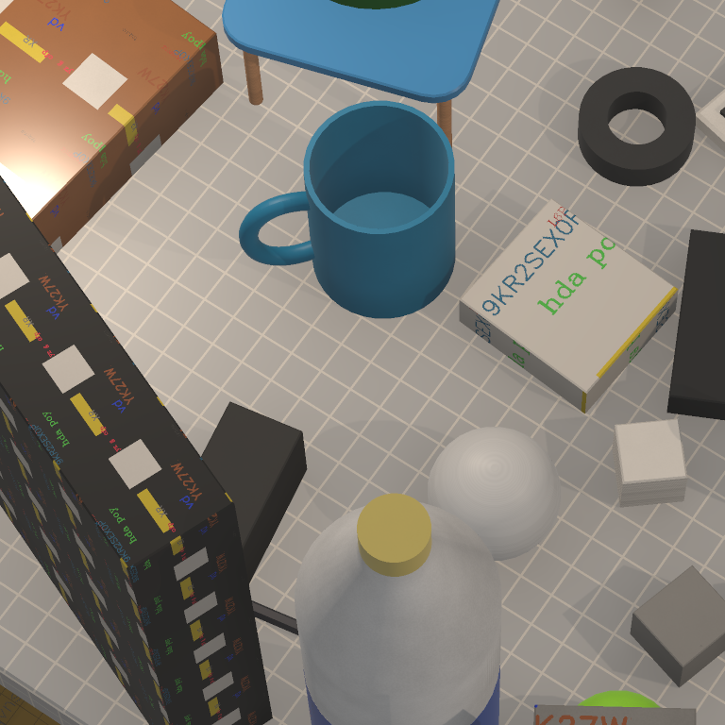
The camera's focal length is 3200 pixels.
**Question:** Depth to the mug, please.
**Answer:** approx. 1.69 metres

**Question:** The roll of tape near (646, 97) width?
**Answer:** approx. 0.06 metres

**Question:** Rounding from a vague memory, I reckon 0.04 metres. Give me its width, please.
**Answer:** approx. 0.06 metres

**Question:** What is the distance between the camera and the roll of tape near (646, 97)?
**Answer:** approx. 1.71 metres

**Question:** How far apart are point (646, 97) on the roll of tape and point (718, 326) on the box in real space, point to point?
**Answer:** approx. 0.14 metres

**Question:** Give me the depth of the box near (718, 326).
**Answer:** approx. 1.64 metres

